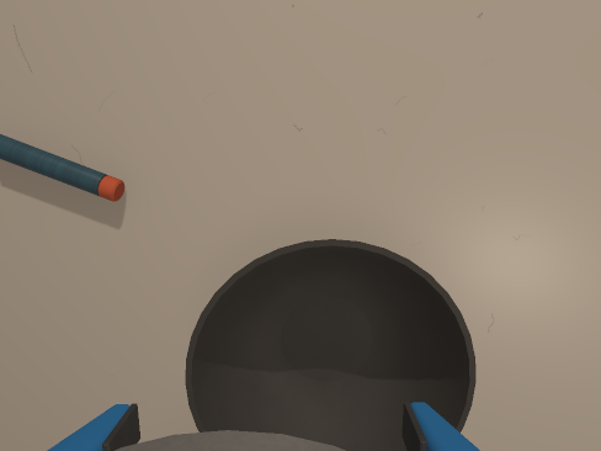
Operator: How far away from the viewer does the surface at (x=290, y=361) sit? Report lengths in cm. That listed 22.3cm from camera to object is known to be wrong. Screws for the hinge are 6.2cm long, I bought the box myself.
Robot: 22.5
